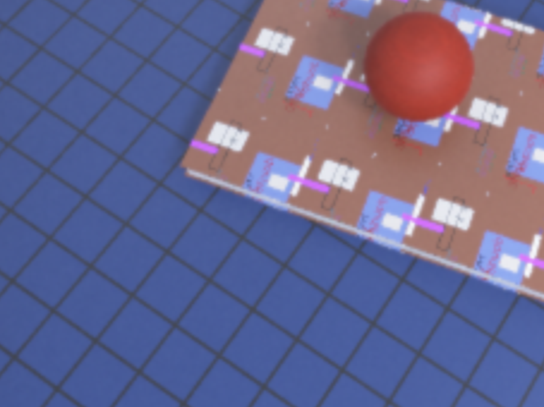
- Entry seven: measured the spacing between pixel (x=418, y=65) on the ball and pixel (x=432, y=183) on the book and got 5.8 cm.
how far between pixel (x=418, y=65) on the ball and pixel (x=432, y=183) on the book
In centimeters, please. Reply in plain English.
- Between pixel (x=418, y=65) on the ball and pixel (x=432, y=183) on the book, the distance is 5.8 cm.
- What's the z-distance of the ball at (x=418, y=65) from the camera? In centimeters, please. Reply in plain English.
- The distance between the lens and the ball at (x=418, y=65) is 33.5 cm.
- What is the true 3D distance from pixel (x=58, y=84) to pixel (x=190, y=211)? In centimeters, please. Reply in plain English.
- Going straight from pixel (x=58, y=84) to pixel (x=190, y=211) covers 9.4 cm.
